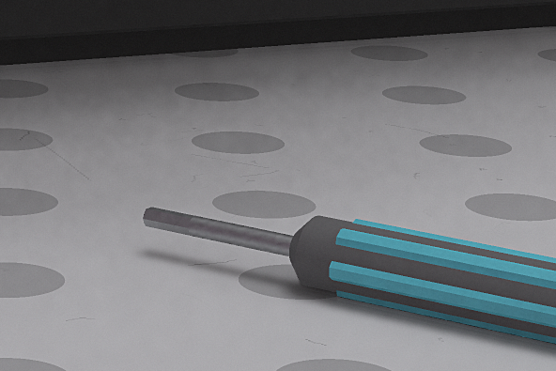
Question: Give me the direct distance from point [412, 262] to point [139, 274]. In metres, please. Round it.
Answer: 0.05 metres

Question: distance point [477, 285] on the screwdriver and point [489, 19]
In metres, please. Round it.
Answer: 0.27 metres

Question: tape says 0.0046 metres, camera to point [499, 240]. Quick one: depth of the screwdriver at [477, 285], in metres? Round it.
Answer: 0.36 metres

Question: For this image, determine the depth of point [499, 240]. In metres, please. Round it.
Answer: 0.0046 metres can't be right. It looks like about 0.42 metres.

